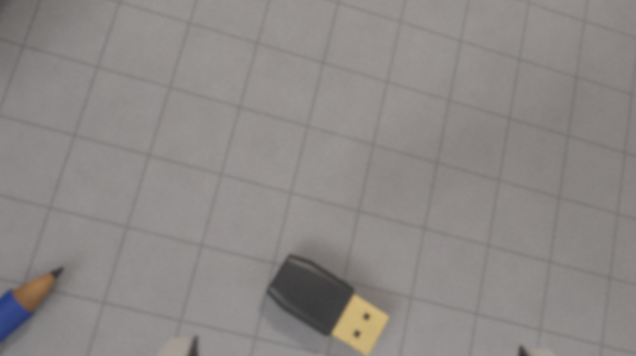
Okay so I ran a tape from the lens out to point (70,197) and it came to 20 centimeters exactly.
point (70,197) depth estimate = 20 centimeters
